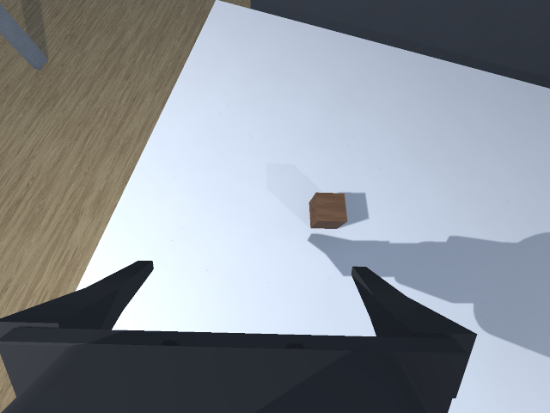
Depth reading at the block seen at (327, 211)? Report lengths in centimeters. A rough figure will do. 23cm
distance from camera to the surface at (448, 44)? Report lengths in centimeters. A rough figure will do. 55cm
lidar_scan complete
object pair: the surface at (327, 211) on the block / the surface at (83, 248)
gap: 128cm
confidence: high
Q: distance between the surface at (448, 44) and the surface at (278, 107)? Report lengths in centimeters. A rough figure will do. 54cm
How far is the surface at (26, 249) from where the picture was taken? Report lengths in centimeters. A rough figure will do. 109cm
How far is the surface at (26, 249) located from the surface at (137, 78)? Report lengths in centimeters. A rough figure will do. 104cm
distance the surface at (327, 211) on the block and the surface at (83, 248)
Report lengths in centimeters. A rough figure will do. 128cm
